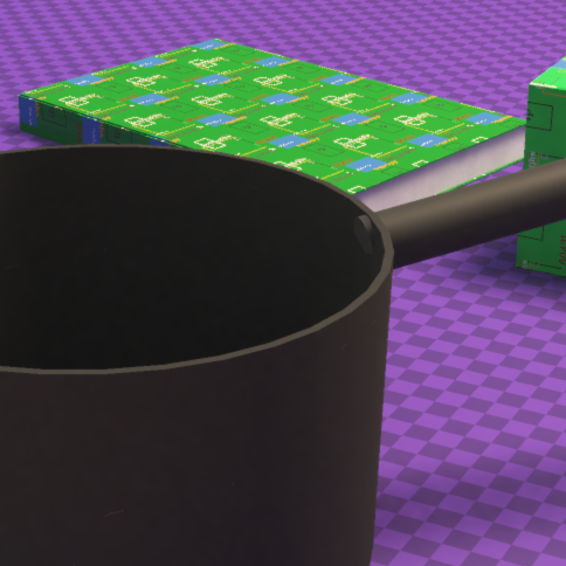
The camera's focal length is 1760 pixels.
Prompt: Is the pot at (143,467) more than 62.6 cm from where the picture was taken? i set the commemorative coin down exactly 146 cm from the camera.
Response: no

